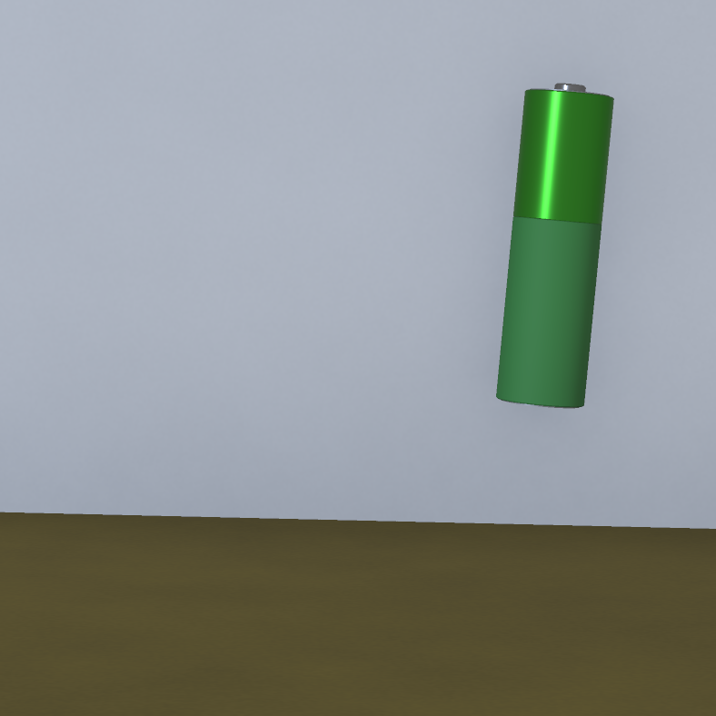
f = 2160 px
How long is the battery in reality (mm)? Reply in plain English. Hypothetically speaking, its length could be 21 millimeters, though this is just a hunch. The overall length of the battery works out to 51 millimeters.
